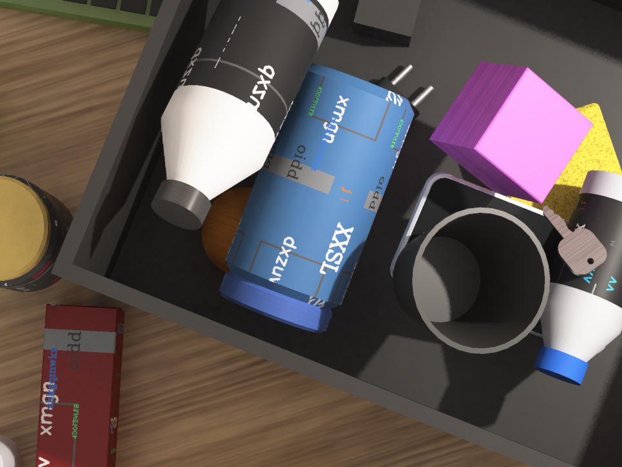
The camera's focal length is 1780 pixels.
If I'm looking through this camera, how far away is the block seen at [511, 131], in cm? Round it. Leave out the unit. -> 100
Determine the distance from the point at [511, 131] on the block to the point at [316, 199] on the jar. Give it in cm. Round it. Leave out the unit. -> 12
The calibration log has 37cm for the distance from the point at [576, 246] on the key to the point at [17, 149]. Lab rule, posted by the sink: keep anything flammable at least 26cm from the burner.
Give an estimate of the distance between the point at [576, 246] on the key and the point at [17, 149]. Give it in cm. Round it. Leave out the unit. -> 37
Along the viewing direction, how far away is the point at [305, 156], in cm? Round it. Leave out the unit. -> 102
